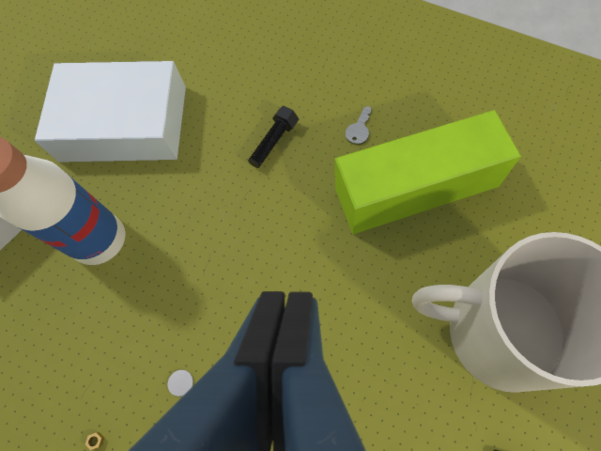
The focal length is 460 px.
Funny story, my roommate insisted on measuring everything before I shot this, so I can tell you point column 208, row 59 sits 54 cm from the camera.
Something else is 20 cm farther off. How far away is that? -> 74 cm
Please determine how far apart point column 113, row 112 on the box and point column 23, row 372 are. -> around 25.1 cm
